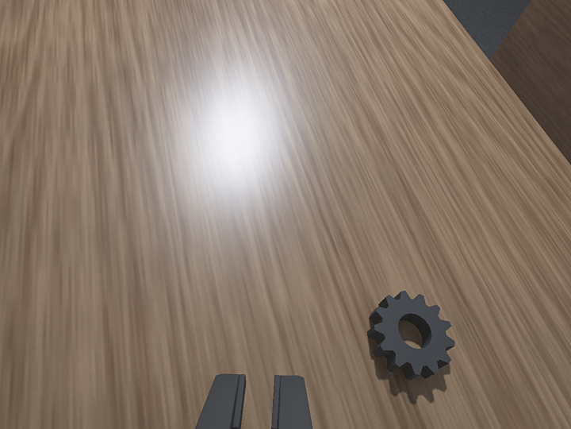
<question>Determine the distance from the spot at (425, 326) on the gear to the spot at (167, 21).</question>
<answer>That's roughly 241 mm.</answer>
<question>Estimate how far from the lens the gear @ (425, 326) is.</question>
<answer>186 mm.</answer>
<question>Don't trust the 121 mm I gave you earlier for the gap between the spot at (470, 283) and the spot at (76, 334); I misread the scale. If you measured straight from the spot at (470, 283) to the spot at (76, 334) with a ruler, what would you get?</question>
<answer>Approximately 179 mm.</answer>
